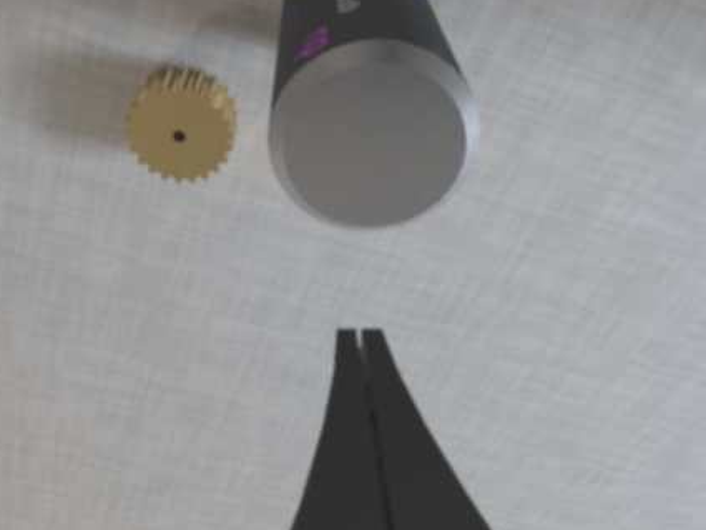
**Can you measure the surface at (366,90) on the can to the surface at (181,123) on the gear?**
14.3 cm

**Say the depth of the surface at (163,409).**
42 cm

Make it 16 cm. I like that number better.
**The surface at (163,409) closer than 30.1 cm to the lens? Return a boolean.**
false

